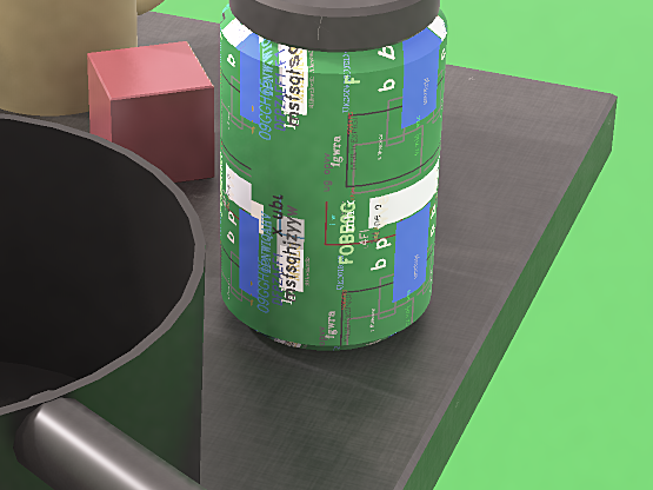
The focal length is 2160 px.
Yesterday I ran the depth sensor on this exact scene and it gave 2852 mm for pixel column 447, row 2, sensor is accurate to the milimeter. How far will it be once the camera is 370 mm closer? 2482 mm.
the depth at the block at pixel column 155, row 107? 810 mm.
